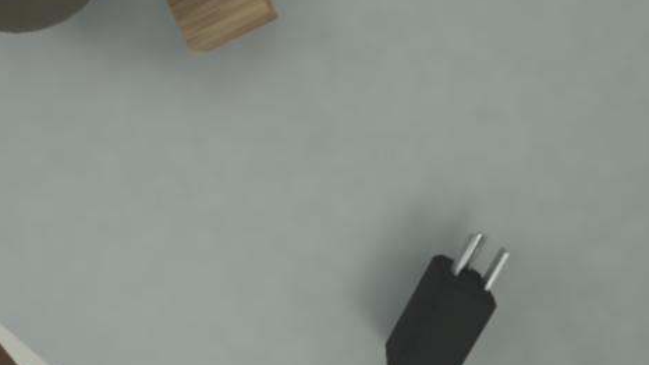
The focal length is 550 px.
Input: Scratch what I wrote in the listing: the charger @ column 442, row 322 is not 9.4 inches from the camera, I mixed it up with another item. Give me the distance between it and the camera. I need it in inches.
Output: About 7.7 inches.
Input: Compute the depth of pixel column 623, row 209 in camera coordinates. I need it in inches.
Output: About 8.5 inches.
